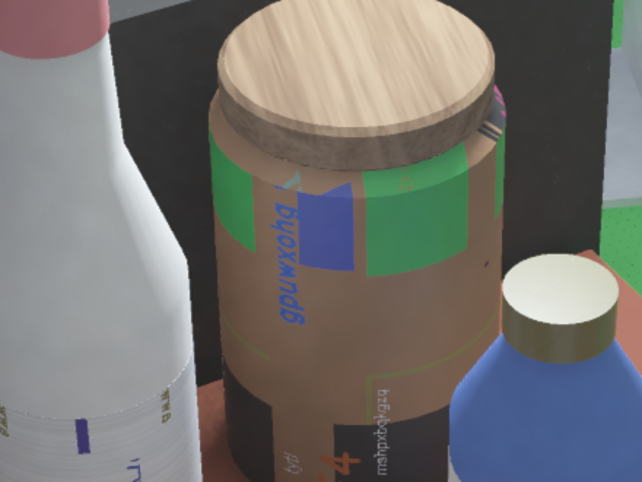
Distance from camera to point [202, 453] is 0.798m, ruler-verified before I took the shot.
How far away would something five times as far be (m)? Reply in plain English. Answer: That comes to 3.99m.
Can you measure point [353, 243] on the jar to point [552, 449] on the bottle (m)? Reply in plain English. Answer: The 3D distance between point [353, 243] on the jar and point [552, 449] on the bottle comes to 0.096m.
